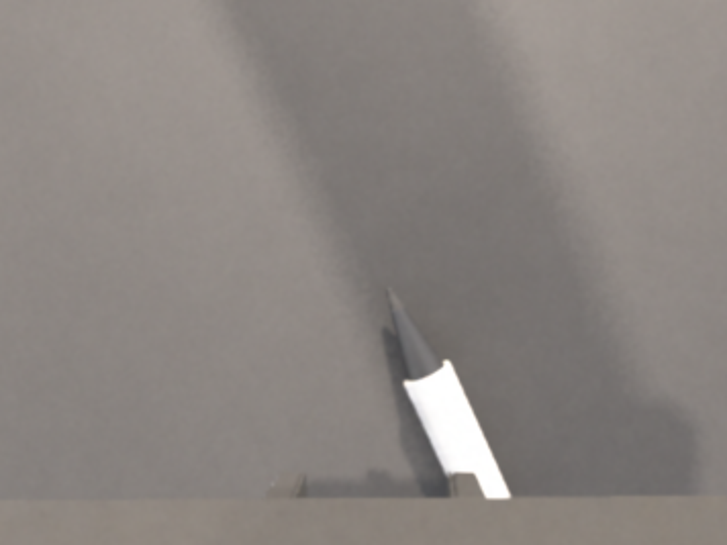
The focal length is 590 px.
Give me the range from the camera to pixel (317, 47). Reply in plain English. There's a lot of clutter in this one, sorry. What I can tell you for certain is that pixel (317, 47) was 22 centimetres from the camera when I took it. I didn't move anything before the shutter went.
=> 22 centimetres from the camera.
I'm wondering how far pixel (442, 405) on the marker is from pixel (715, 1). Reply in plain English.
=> 17.1 centimetres
